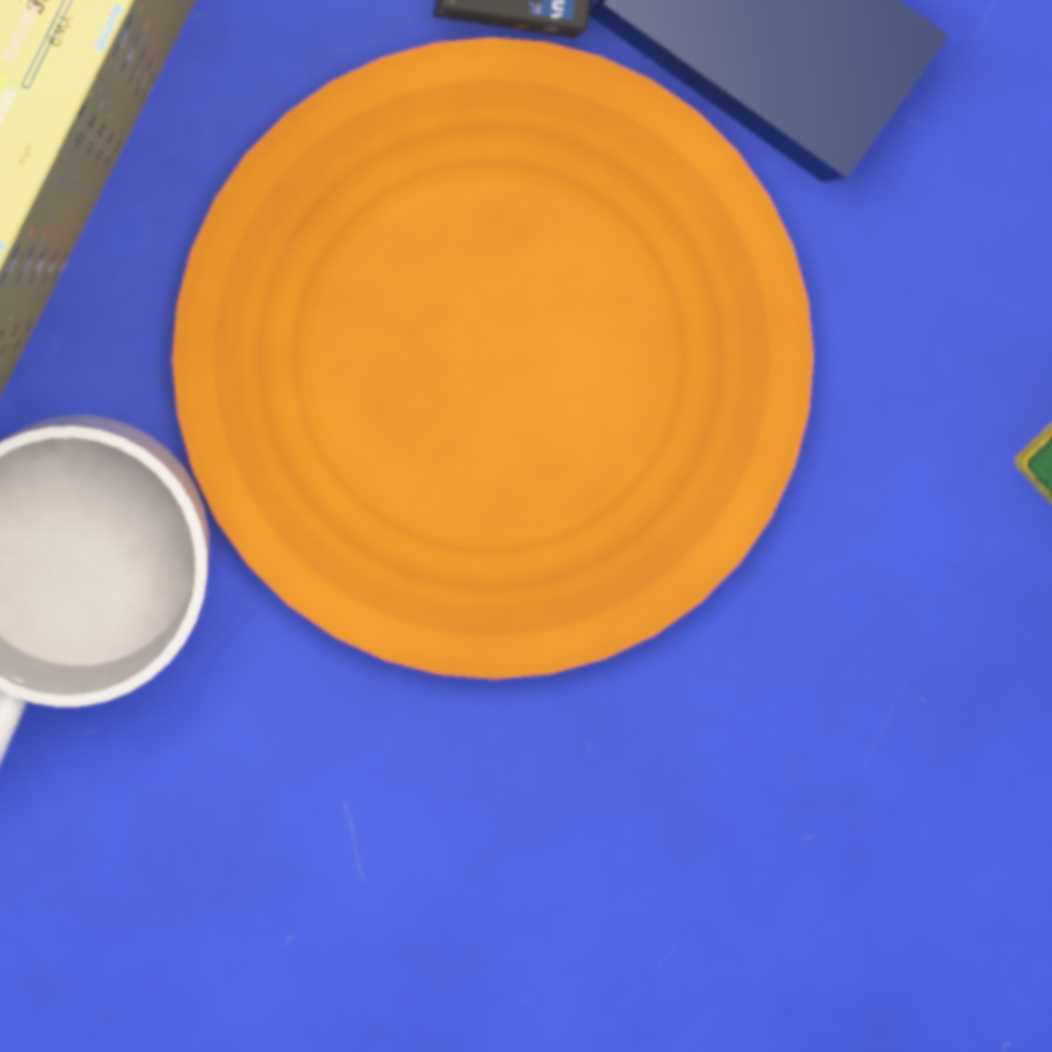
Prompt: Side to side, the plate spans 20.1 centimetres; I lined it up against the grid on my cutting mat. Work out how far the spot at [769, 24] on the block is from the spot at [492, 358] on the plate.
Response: 14 centimetres

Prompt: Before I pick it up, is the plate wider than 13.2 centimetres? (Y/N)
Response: Y

